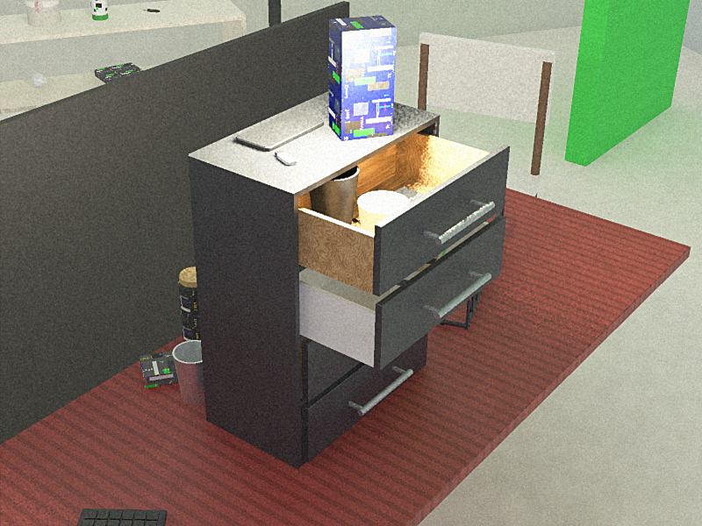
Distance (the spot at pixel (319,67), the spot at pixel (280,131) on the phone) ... 113 centimetres
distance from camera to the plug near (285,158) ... 154 centimetres
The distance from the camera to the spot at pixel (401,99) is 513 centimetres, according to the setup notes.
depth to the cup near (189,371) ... 184 centimetres
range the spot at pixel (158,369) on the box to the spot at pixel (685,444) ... 163 centimetres
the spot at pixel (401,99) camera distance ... 513 centimetres
